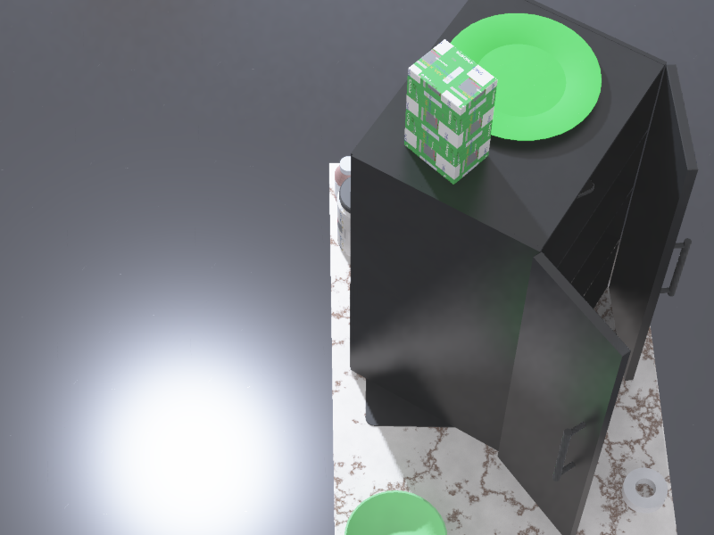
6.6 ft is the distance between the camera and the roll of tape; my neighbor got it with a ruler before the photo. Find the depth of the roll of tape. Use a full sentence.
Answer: The camera is separated from the roll of tape by 6.6 ft.
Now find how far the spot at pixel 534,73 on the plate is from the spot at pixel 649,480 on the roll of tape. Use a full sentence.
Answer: Measured in 3D, the distance from the spot at pixel 649,480 on the roll of tape to the spot at pixel 534,73 on the plate is 1.8 ft.
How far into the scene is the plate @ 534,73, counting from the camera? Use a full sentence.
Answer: Relative to the camera, the plate @ 534,73 sits at a depth of 5.8 ft.
